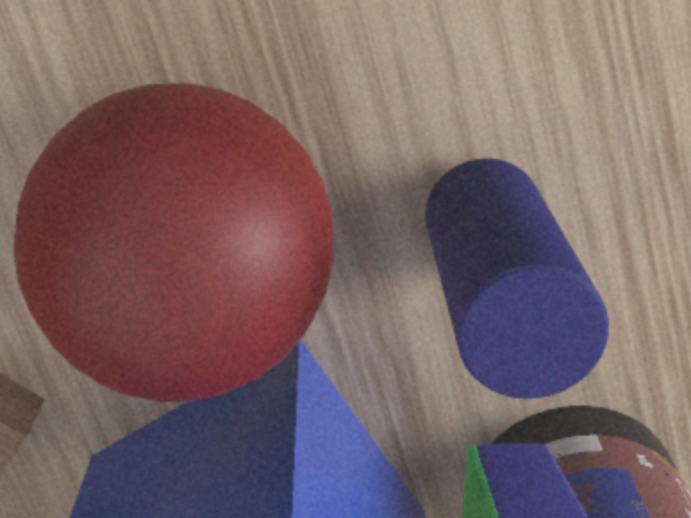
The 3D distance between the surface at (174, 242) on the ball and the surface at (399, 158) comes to 84 millimeters.
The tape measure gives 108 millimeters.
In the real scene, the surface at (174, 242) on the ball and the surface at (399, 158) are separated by 108 millimeters, point to point.
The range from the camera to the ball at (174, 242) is 253 millimeters.
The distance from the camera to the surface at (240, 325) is 264 millimeters.
